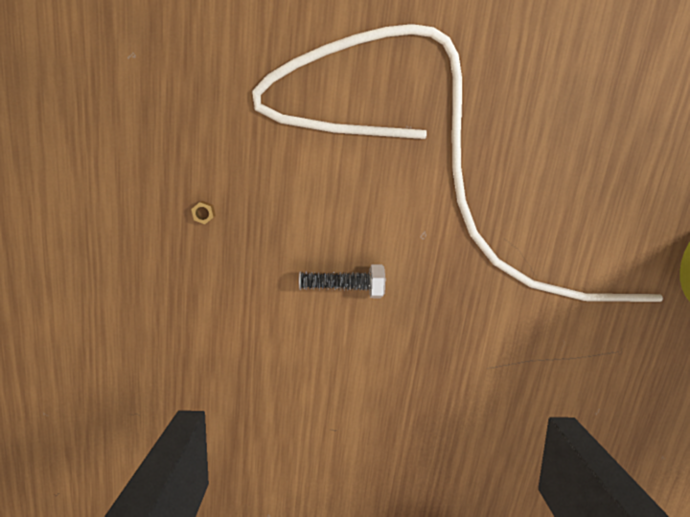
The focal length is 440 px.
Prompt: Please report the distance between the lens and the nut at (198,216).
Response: Roughly 21.9 cm

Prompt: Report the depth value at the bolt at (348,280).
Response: Roughly 22.2 cm

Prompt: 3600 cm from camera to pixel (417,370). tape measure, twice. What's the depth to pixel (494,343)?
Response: Roughly 24.8 cm

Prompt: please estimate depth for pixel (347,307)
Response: Roughly 23.9 cm

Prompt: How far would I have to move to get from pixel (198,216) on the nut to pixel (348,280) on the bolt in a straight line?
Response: Roughly 8.1 cm

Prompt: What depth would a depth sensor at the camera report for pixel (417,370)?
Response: That 3600 cm doesn't fit this picture. I'd estimate 25.1 cm.

